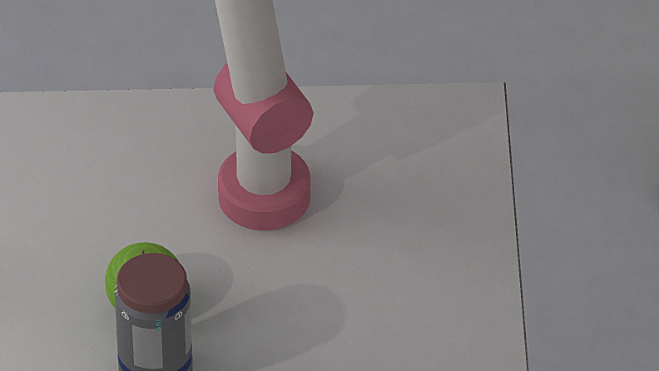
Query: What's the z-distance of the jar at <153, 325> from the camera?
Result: approximately 3.89 metres
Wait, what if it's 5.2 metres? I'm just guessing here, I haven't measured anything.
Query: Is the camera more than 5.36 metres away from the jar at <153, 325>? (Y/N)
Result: N
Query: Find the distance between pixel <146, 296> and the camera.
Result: approximately 3.88 metres
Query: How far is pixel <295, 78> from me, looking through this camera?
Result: approximately 5.52 metres
